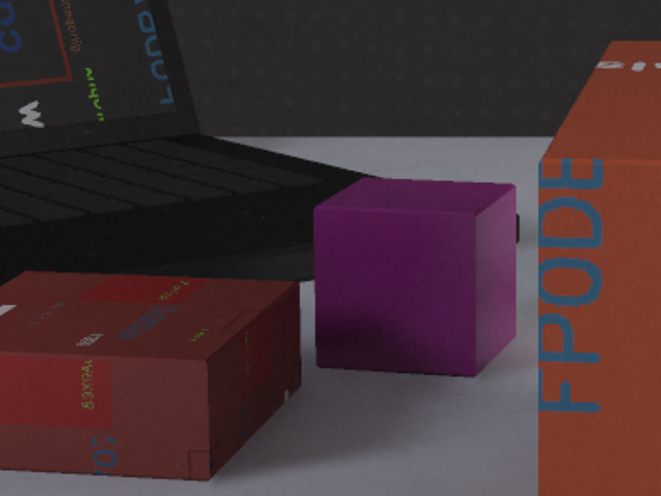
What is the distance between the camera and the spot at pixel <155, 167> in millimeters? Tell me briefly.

Maybe 924 mm.

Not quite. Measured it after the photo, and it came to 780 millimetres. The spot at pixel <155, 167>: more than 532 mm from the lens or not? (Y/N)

Y

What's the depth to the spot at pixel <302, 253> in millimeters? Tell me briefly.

667 mm.

